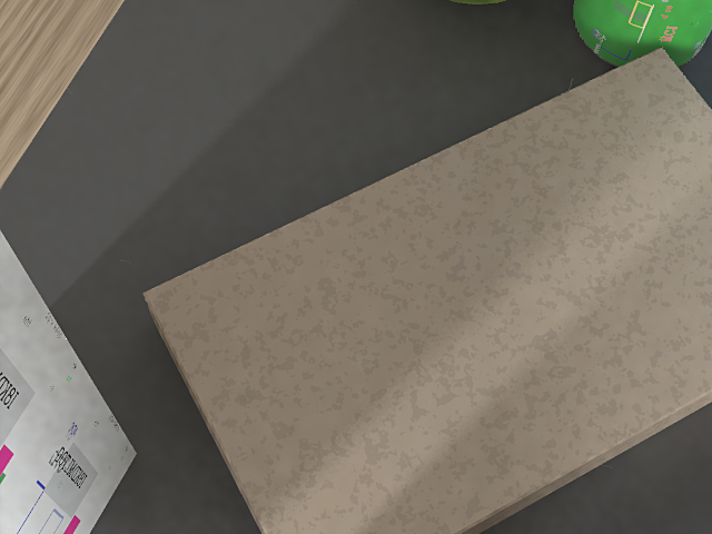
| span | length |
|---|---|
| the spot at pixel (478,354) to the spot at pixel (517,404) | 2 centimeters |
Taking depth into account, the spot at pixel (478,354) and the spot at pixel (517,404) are 2 centimeters apart.
